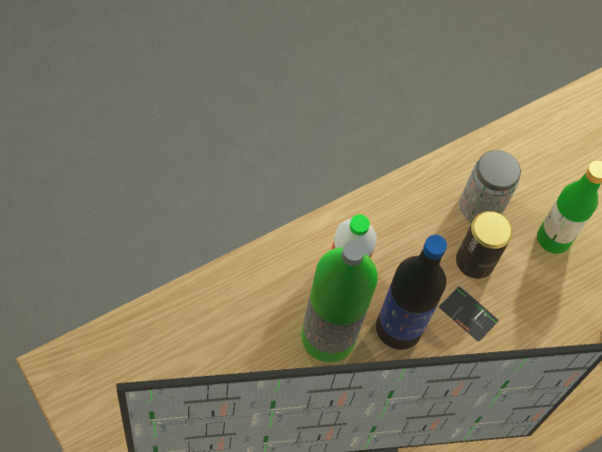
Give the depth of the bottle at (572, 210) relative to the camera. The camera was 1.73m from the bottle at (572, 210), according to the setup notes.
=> 1.73m
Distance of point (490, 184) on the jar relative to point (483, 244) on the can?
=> 0.1m
